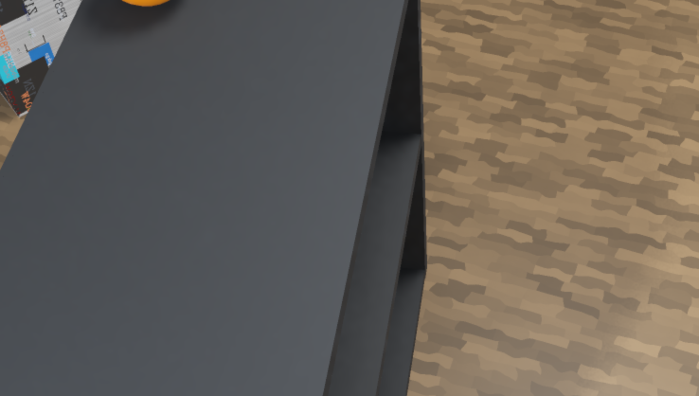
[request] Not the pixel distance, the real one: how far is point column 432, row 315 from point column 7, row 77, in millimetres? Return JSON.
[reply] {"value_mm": 557}
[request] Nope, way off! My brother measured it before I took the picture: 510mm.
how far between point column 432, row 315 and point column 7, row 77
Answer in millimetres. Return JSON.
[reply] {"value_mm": 510}
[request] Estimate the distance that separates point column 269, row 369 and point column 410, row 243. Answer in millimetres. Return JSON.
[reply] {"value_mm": 460}
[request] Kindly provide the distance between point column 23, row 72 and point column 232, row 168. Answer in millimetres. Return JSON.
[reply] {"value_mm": 615}
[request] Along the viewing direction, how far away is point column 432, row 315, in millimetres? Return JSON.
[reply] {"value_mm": 990}
